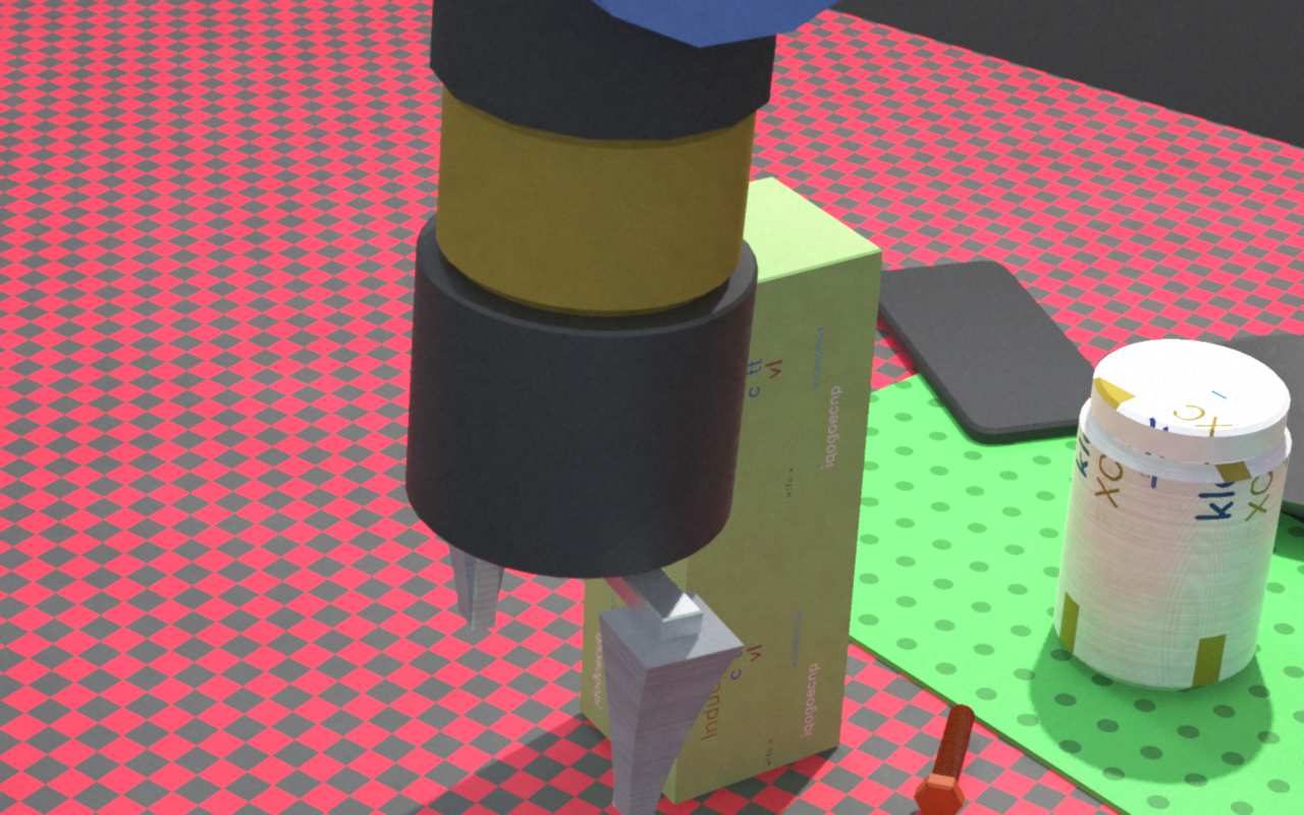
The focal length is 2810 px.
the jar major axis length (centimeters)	13.4
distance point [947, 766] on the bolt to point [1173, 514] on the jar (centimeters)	12.6
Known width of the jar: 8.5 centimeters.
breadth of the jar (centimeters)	8.5
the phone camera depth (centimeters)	141.6
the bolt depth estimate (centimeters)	110.9
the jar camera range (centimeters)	112.8
